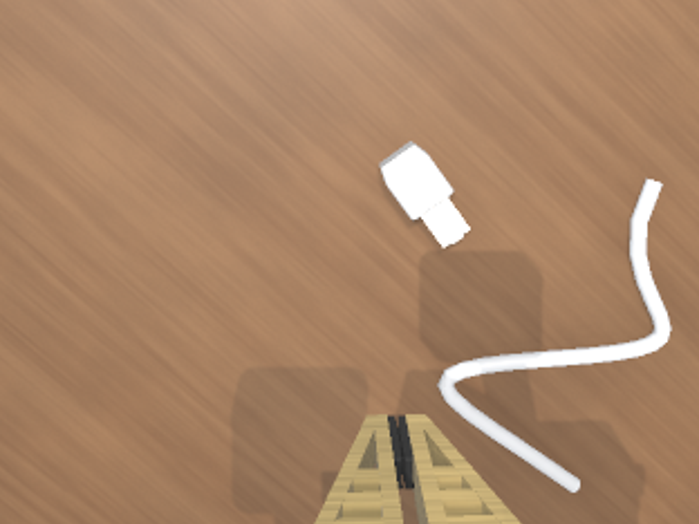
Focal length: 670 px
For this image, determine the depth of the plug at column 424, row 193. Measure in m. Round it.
0.23 m

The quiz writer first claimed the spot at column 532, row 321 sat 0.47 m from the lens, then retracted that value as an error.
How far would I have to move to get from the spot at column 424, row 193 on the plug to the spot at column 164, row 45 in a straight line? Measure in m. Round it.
0.1 m

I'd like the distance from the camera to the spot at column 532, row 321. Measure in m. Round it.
0.26 m

